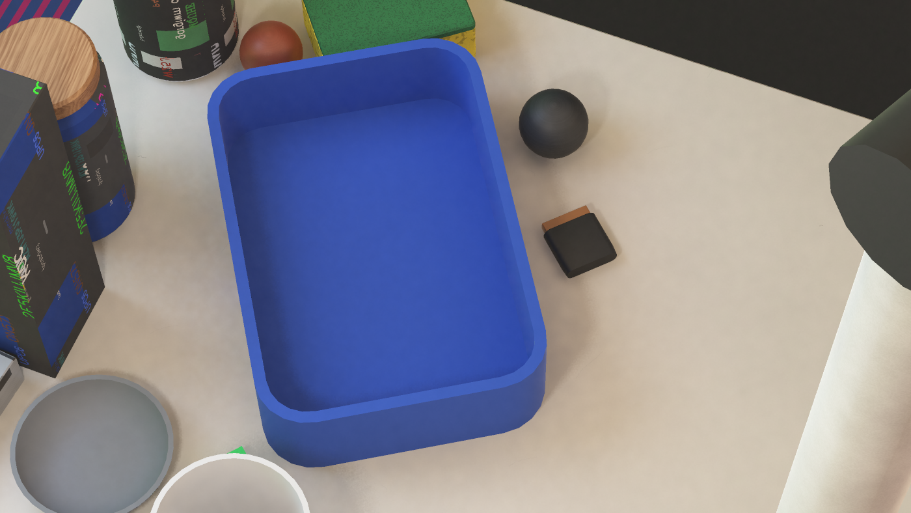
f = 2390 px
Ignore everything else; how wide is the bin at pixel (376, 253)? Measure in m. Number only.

0.17

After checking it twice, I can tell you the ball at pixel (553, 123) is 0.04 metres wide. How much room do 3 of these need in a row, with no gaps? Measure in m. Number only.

0.12

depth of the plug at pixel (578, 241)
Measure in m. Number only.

1.38

